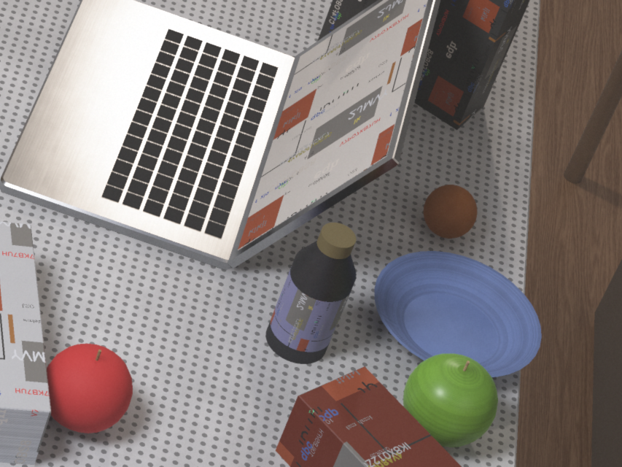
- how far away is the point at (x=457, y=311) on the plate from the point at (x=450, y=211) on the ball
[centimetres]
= 10
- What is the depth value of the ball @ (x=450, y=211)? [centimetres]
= 235
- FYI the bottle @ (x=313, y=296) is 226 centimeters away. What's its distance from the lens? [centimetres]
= 226
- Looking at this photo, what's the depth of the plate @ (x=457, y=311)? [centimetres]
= 242
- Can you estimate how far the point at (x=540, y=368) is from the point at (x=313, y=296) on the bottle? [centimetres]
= 143
